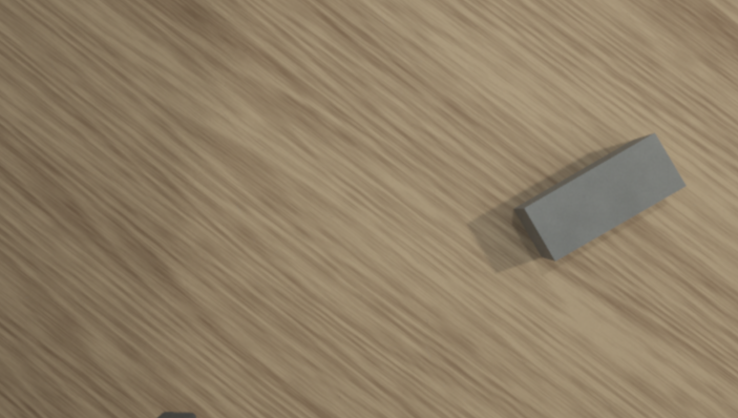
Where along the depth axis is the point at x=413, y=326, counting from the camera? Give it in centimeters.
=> I'd estimate 34 centimetres.
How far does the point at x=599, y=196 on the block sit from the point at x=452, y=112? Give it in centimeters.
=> ~10 centimetres
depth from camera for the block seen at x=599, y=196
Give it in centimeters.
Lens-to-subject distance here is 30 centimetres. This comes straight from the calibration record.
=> No need to estimate: it's 30 centimetres.
